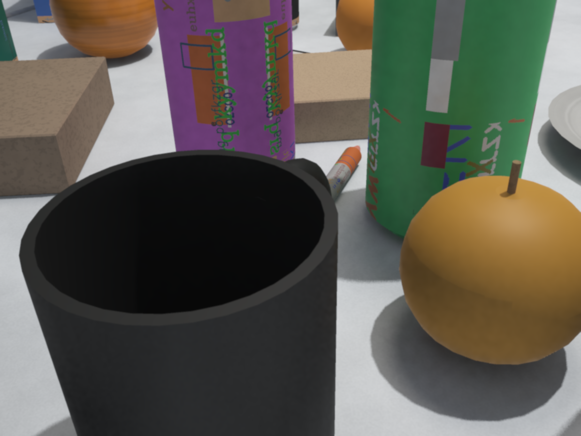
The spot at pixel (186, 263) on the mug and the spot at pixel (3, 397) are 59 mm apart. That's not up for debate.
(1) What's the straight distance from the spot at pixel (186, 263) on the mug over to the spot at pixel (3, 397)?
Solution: 59 mm
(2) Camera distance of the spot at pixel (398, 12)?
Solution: about 161 mm
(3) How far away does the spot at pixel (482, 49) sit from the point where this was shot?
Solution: about 155 mm
